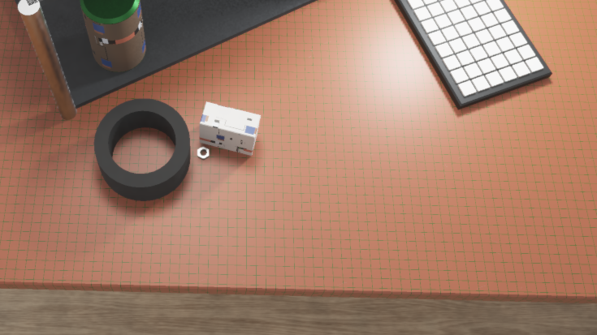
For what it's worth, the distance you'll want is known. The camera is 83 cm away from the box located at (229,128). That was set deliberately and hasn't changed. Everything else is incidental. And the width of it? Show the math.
Distance = 83.0 cm (given)
Opposite edges: (201, 121), (256, 135)
Apparent span = sqrt((256 - 201)**2 + (135 - 121)**2) = 57 px
Focal length ~ 740 px
Real span = distance * apparent span / focal length = 83.0 * 57 / 740 = 6.4 cm
